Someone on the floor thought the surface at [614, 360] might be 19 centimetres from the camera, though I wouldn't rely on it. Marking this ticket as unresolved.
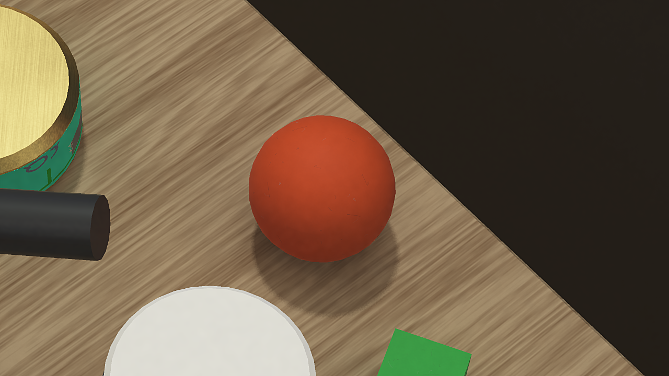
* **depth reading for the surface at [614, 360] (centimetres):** 78.6
